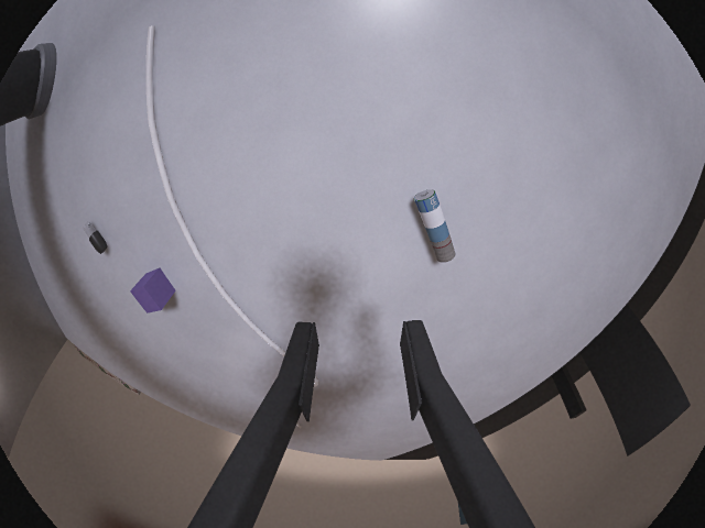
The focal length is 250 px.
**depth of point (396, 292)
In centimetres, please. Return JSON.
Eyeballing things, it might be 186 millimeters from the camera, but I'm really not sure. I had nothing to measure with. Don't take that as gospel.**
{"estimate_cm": 19.6}

